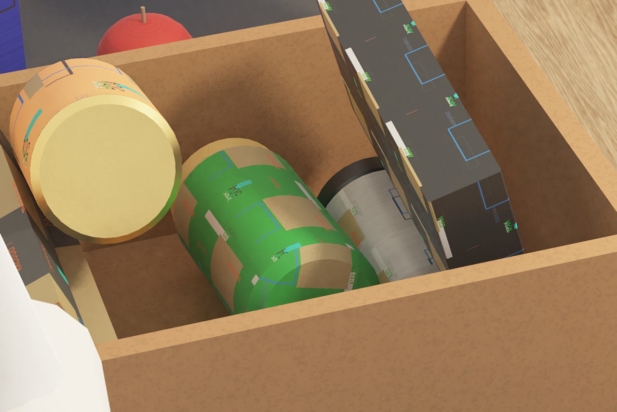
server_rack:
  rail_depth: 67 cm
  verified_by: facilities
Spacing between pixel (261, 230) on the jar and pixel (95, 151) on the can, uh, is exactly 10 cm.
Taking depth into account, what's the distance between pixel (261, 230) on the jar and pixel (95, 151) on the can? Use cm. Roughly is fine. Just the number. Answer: 10
